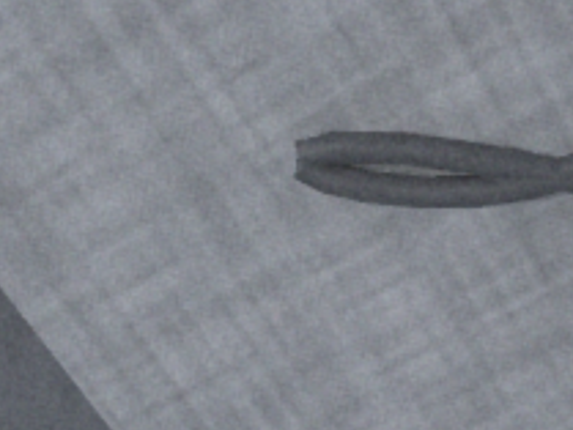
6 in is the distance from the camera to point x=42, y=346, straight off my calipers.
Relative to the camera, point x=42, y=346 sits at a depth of 6 in.
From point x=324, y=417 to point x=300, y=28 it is 3 in.
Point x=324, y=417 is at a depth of 6 in.
